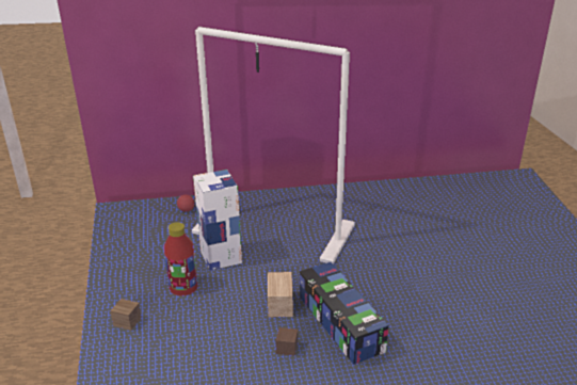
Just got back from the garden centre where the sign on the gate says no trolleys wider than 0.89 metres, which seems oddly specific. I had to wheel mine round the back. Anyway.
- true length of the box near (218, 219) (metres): 0.2
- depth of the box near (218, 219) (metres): 1.4
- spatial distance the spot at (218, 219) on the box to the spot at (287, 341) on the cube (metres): 0.31
